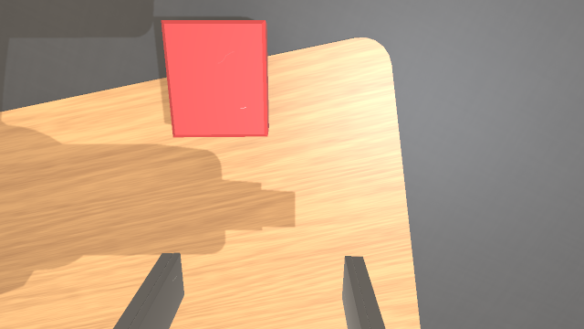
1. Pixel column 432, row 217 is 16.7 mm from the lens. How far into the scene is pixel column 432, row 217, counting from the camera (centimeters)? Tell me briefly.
I think there's been a mix-up: it looks like 16.7 cm, not 16.7 mm.
